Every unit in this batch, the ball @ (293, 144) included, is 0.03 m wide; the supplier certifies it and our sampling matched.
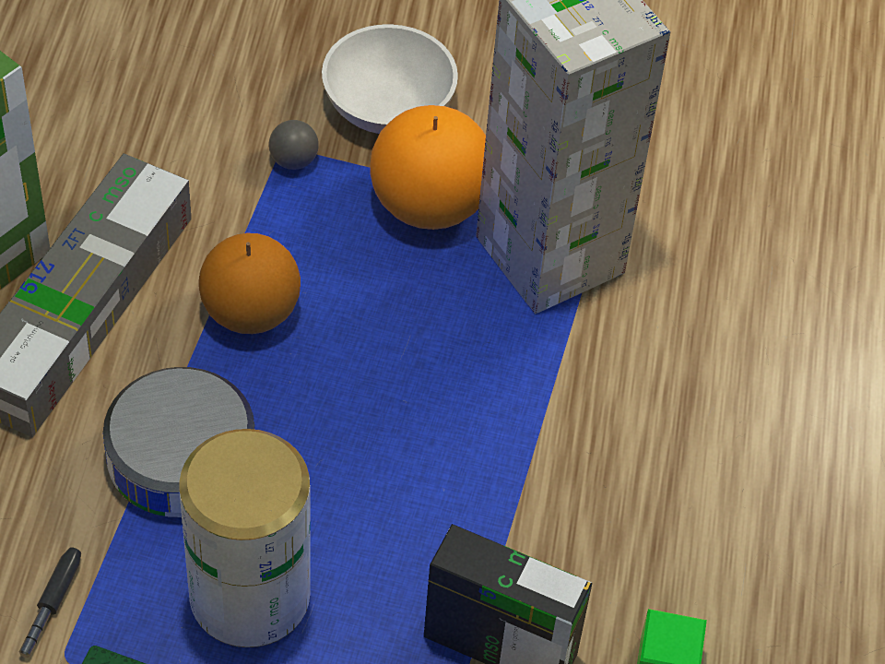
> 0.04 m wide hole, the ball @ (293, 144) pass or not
yes
